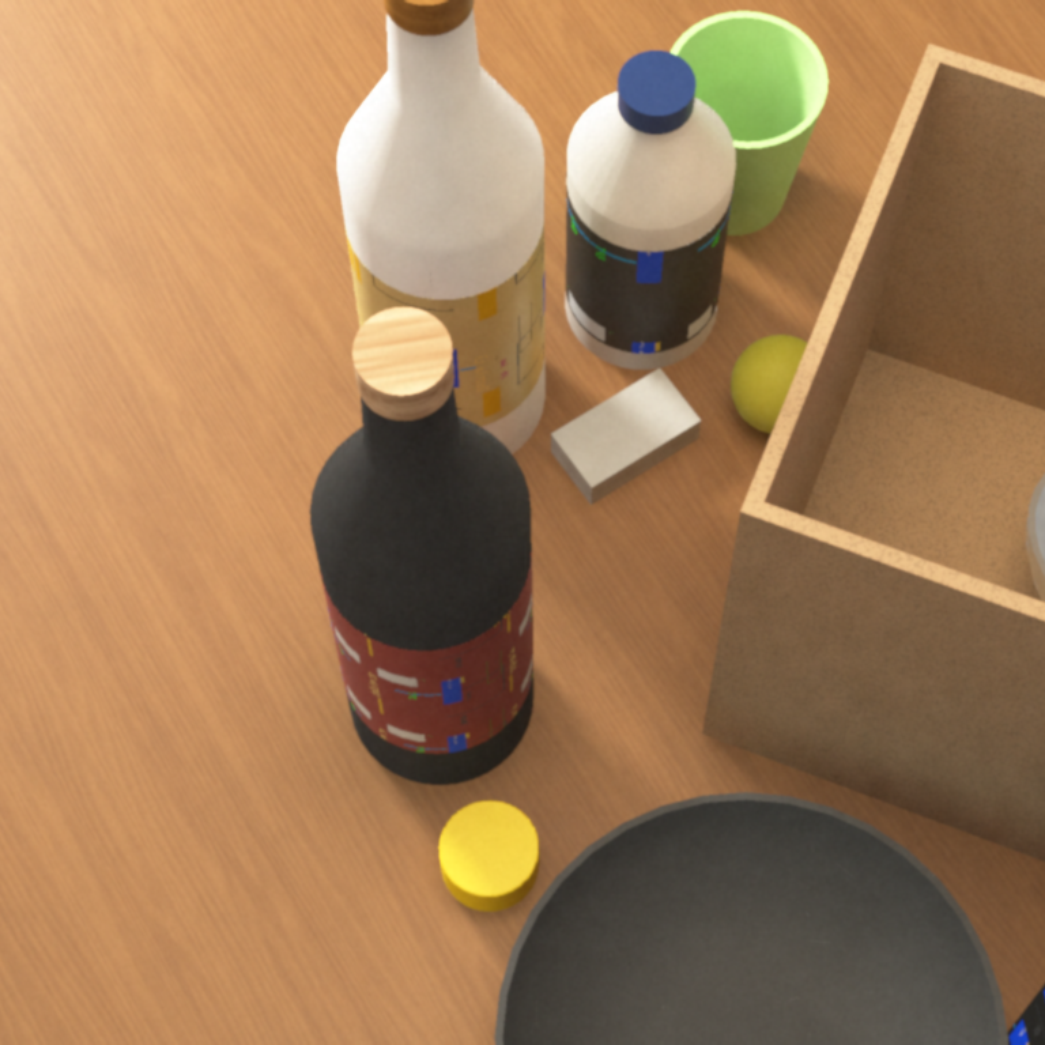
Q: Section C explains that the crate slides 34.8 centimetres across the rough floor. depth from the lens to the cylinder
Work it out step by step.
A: Physical span ≈ 3.8 cm
Edge pixels: (440, 855), (538, 855)
Span in pixels = 538 − 440 = 98 px
Focal length ≈ 2440 px
Distance from the camera = focal length × physical span ÷ span in pixels = 2440 × 3.8 ÷ 98 = 94.6 cm
